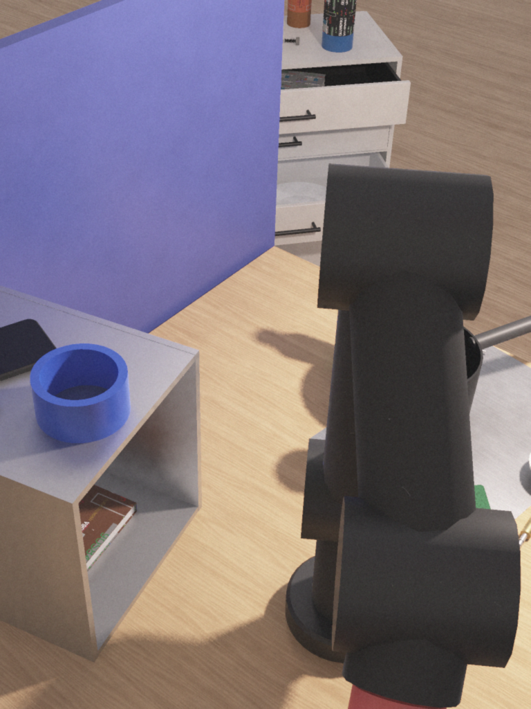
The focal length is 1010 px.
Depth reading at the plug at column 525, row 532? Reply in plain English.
Roughly 121.9 cm.
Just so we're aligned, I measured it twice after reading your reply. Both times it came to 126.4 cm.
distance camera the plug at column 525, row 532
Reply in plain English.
126.4 cm.
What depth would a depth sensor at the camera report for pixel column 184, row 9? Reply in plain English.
It's 133.5 cm away.
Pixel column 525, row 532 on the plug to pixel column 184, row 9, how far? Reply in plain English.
Straight line: 80.7 cm.
